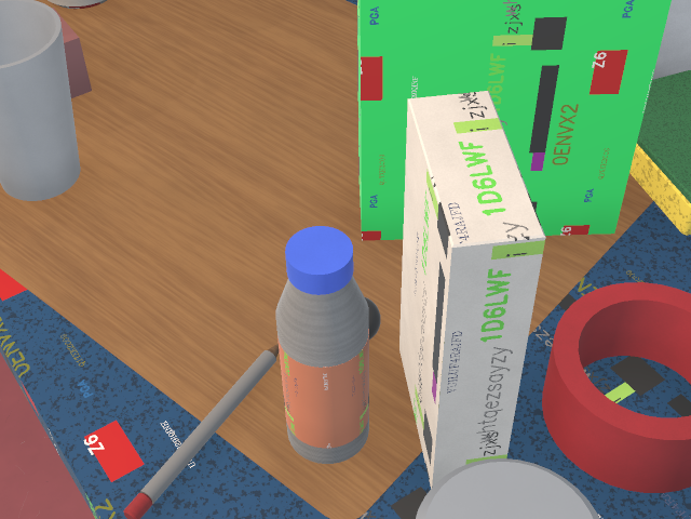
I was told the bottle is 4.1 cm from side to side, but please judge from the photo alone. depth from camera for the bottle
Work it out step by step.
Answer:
Physical span: about 4.2 cm
Edge pixels: (279, 344), (368, 344)
Span in the image = 368 - 279 = 89 px
Focal length: about 1030 px
Depth = focal length * physical span / span in the image = 1030 * 4.2 / 89 = 48.6 cm
